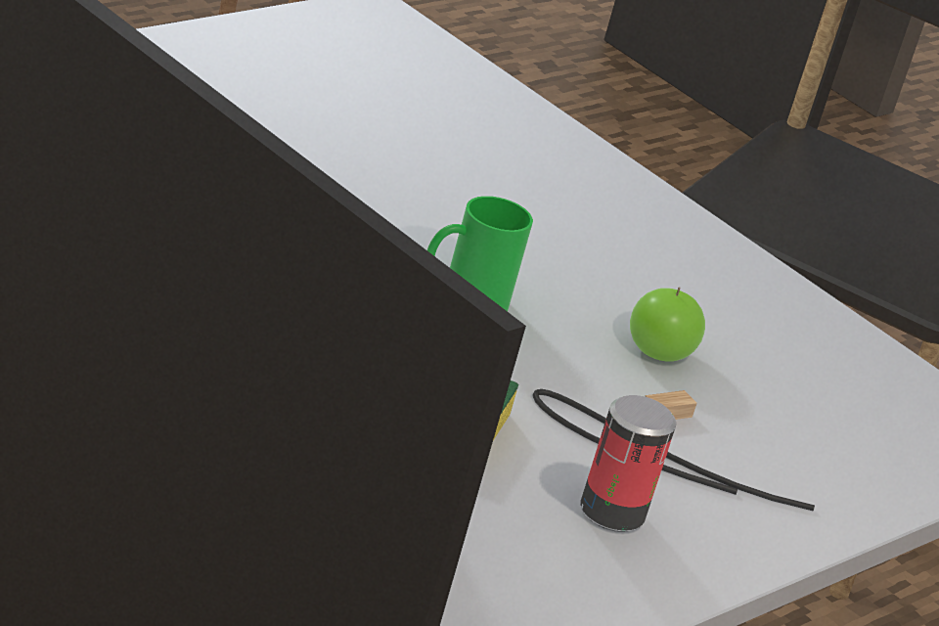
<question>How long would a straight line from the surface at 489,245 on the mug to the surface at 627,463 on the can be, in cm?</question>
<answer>approx. 38 centimetres</answer>
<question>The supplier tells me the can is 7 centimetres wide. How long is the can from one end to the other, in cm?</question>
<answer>approx. 14 centimetres</answer>
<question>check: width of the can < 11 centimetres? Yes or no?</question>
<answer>yes</answer>
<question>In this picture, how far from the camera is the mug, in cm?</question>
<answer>approx. 312 centimetres</answer>
